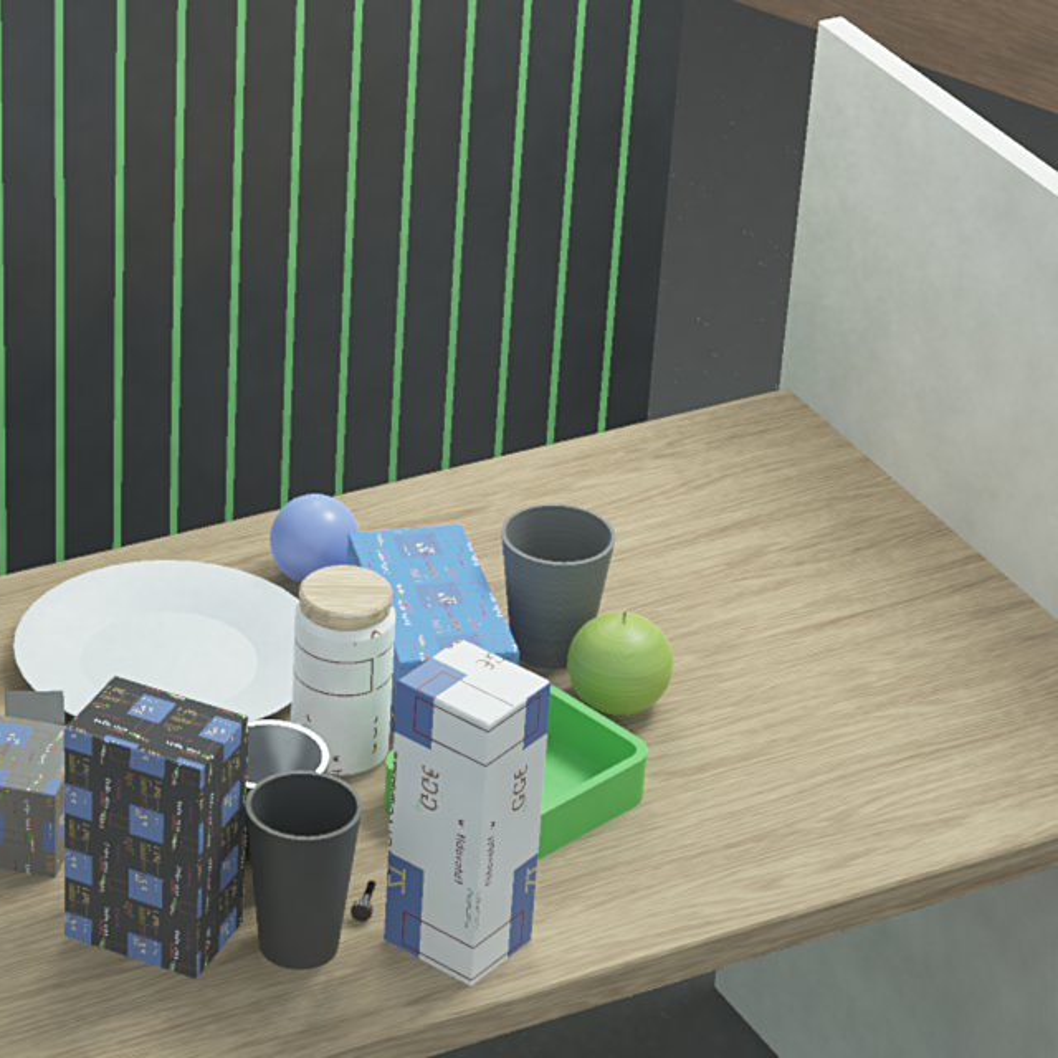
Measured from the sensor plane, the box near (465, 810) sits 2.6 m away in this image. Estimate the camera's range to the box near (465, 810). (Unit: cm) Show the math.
Distance ~ 260.0 cm, as given
There's nothing to calculate: the depth is 260.0 cm.
